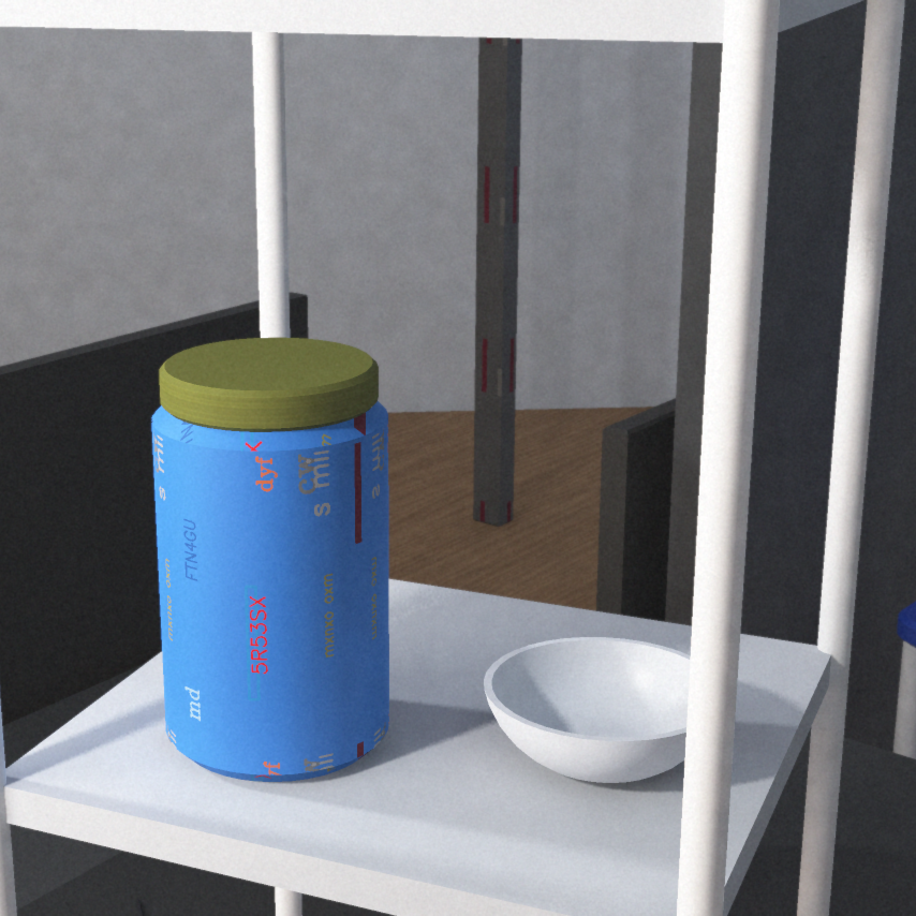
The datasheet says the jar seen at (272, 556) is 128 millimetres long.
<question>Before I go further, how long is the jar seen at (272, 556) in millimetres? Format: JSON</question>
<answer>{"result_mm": 128}</answer>
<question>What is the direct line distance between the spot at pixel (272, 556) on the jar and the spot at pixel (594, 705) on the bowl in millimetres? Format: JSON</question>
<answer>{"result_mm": 123}</answer>
